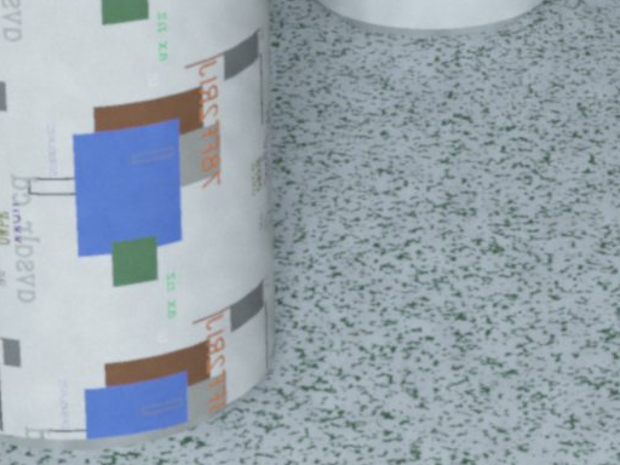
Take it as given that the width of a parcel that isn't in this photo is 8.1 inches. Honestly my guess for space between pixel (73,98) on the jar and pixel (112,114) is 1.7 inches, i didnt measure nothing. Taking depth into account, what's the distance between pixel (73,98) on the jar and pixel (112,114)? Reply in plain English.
Between pixel (73,98) on the jar and pixel (112,114), the distance is 0.3 inches.
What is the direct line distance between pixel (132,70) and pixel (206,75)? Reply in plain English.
The straight-line distance between pixel (132,70) and pixel (206,75) is 0.7 inches.
